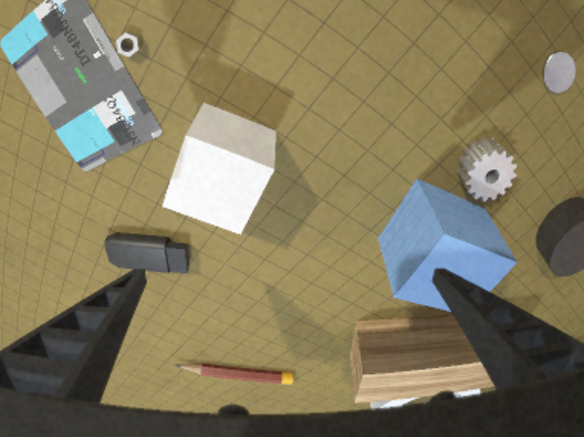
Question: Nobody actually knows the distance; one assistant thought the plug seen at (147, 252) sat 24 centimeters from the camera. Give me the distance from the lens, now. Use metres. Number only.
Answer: 0.196

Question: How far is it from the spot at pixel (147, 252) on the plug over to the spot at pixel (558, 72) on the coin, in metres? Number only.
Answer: 0.24

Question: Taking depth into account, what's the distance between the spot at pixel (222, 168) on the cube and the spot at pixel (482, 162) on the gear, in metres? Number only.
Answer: 0.12

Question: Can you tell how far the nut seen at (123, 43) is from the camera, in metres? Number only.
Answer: 0.134

